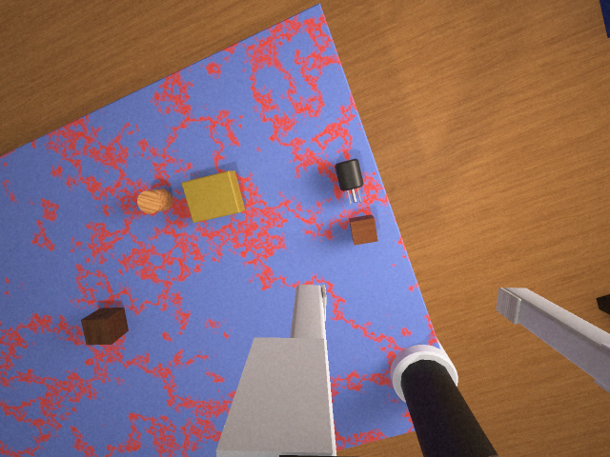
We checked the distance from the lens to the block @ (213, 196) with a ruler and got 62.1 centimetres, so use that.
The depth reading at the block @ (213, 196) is 62.1 centimetres.
